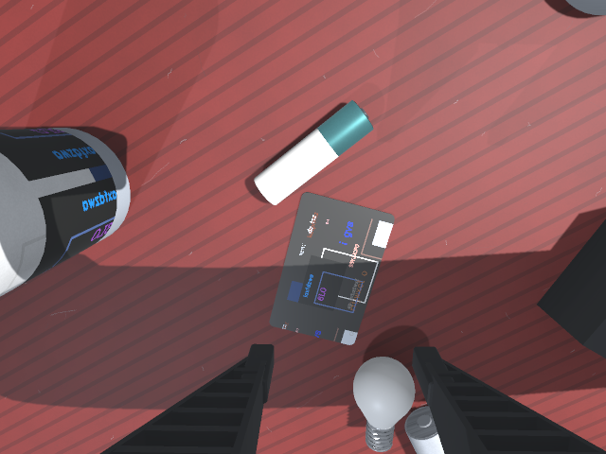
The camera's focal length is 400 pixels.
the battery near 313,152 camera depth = 199 millimetres.
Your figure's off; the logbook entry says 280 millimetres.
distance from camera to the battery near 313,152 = 280 millimetres.
